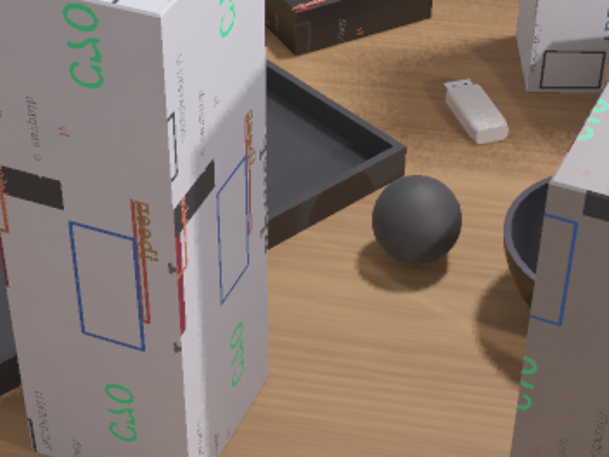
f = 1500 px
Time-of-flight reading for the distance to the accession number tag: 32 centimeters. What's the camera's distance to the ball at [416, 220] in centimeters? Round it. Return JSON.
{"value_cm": 64}
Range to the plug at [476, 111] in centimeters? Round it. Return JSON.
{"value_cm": 75}
